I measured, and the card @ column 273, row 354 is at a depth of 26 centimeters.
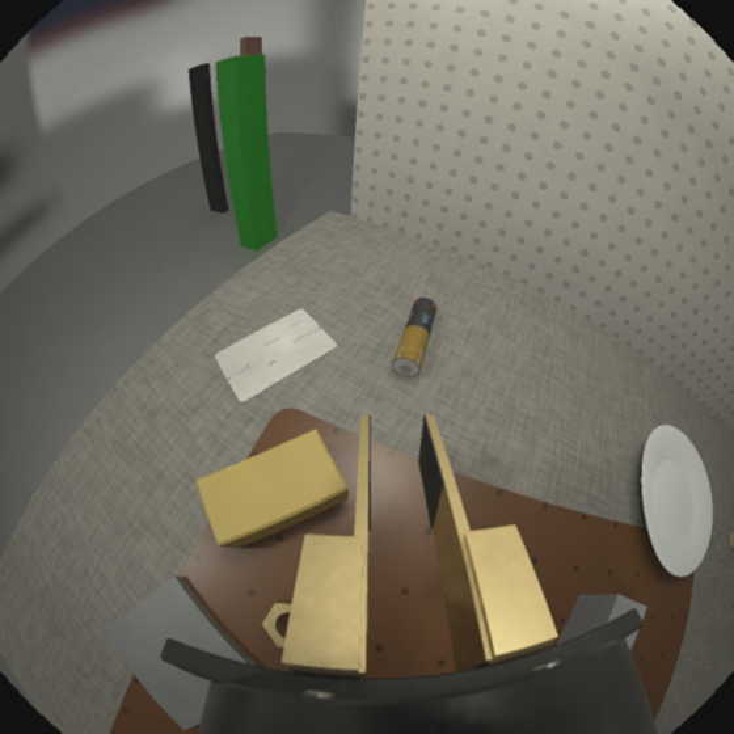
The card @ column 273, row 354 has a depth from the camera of 26 centimeters.
